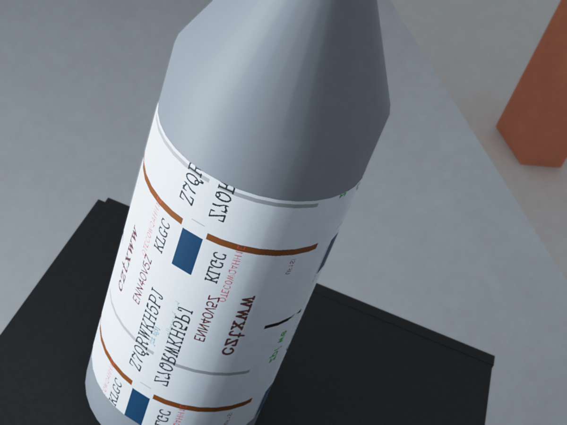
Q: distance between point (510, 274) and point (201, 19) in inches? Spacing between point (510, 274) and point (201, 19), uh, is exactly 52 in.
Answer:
52 in.
